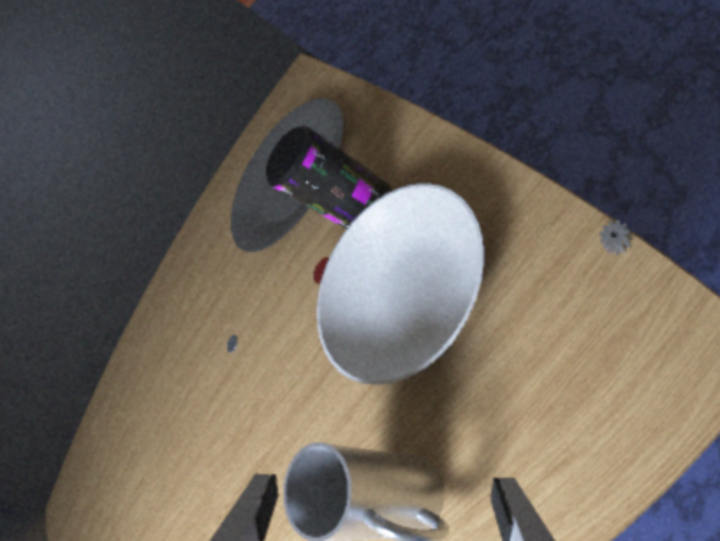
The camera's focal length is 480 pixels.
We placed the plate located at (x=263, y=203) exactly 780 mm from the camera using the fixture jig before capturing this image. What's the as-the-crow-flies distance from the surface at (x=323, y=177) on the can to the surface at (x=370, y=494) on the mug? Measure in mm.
312
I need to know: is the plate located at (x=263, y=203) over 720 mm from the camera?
yes
